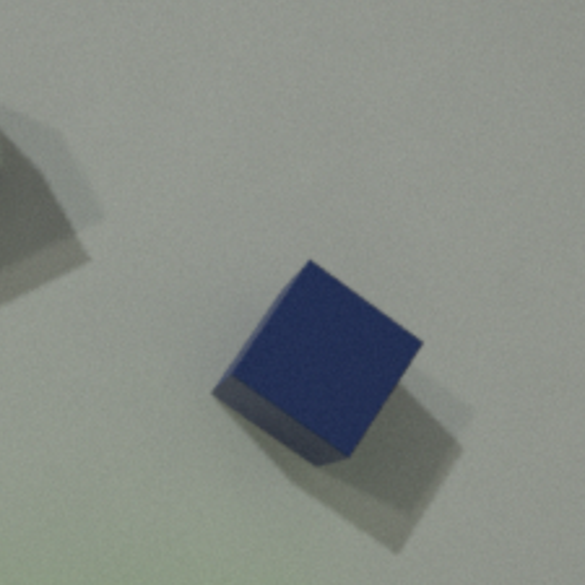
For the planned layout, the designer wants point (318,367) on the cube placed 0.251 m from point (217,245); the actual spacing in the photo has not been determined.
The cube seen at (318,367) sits 0.275 m from the camera.
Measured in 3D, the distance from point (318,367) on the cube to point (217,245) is 0.06 m.
